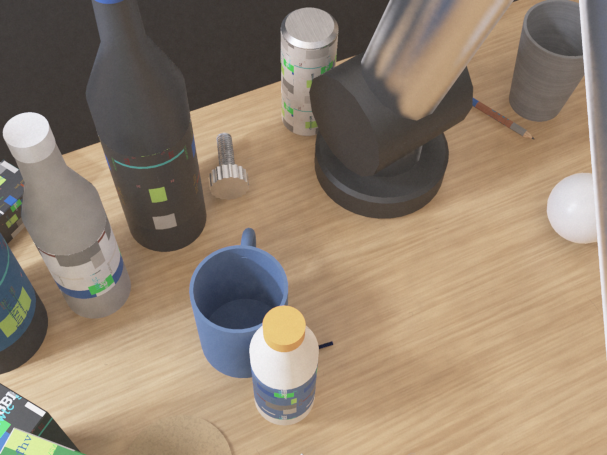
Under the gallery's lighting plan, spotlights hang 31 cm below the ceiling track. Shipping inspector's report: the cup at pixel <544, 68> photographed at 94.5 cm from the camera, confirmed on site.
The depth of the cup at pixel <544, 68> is 94.5 cm.
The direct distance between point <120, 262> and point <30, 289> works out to 9.7 cm.
